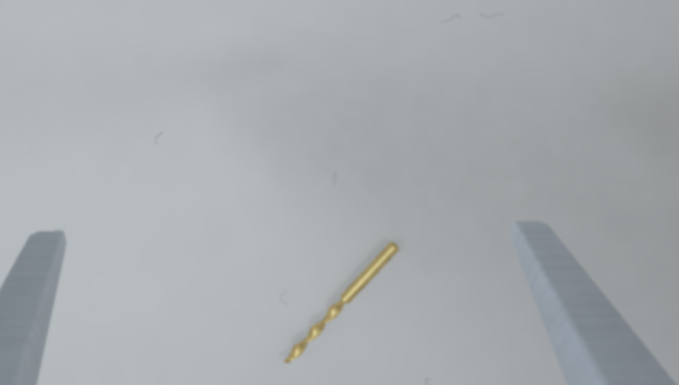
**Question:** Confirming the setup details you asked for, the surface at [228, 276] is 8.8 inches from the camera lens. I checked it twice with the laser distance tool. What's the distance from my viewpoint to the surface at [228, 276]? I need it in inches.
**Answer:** Using the given value, 8.8 inches.

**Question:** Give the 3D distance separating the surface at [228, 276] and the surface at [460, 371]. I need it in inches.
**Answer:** I get 3.6 inches.

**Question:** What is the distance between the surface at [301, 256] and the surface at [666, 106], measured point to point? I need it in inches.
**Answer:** Straight line: 4.8 inches.

